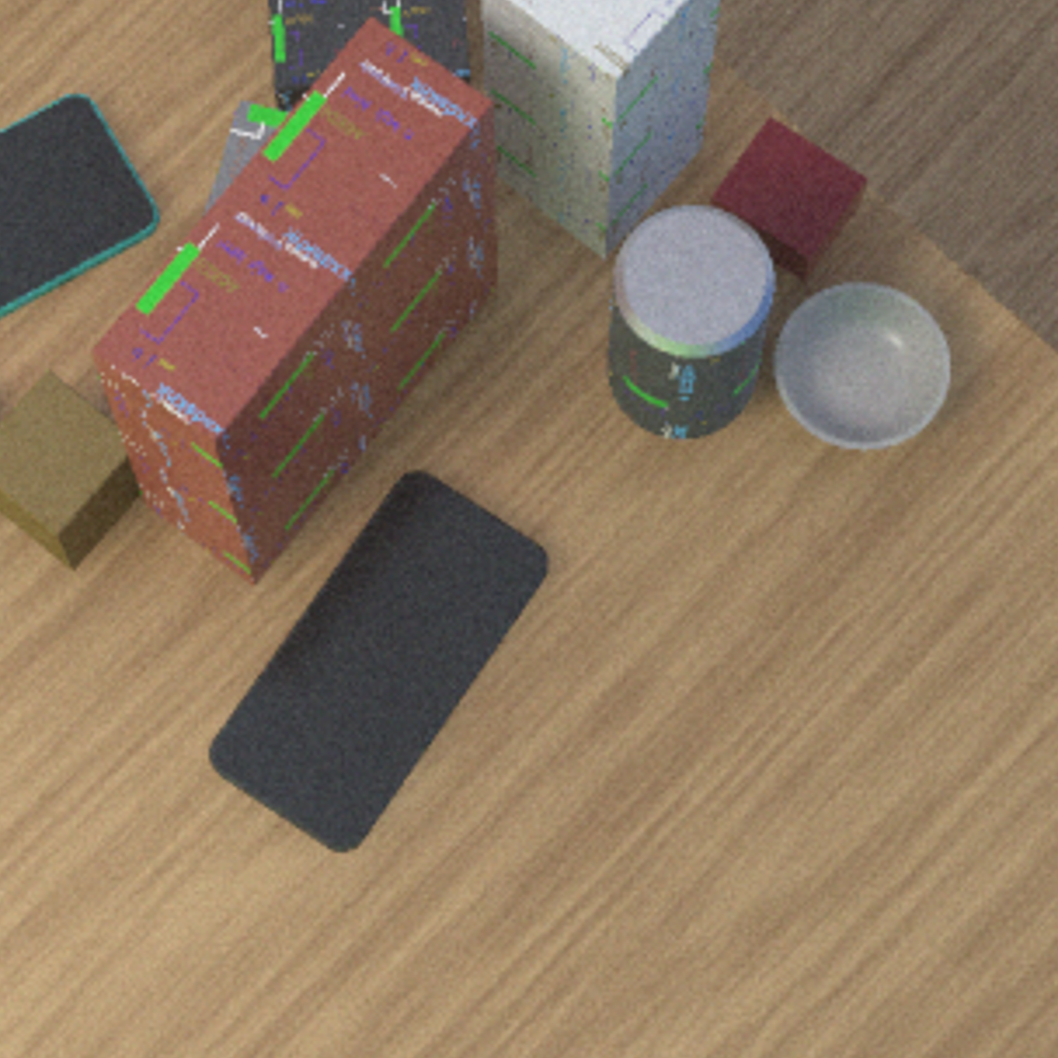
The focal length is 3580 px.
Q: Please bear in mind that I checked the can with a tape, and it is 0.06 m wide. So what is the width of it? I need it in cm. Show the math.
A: Actual span = 6.0 cm (from the question)
So the width is 6.0 cm.
